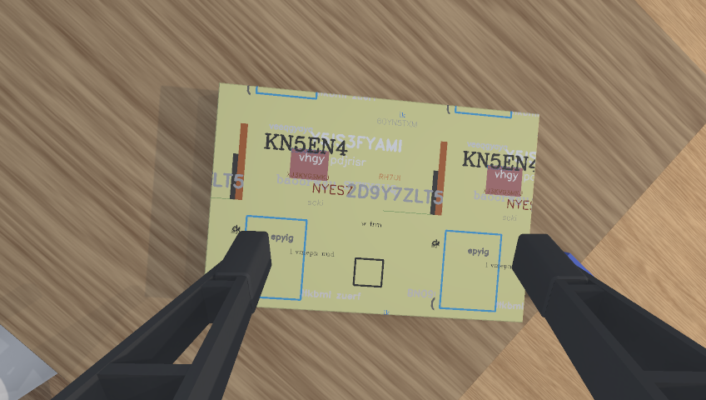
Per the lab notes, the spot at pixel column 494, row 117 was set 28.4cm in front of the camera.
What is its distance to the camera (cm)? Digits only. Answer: 28.4
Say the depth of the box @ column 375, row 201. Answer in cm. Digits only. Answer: 27.8
